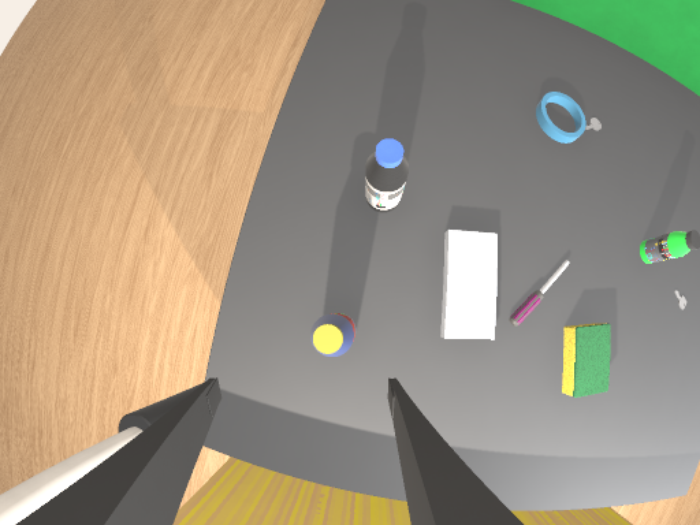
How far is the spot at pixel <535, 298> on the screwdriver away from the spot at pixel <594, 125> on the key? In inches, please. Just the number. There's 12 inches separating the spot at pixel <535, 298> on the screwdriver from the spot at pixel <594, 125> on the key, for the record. 12
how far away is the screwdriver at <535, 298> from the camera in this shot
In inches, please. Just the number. 15.4
